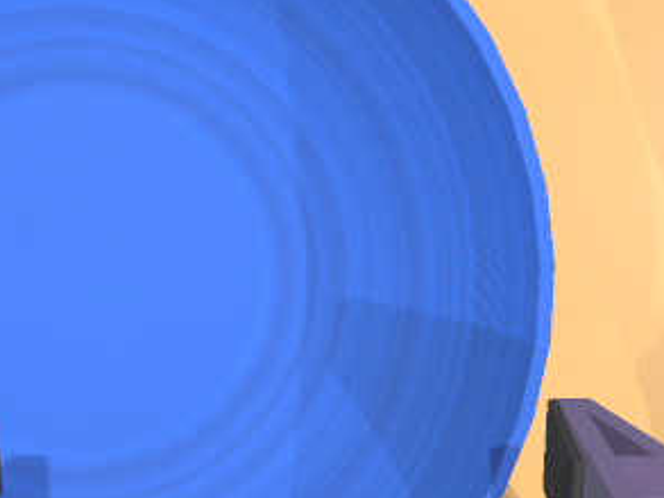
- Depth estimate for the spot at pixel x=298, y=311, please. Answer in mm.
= 248
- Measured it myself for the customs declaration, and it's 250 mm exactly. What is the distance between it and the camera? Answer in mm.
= 250
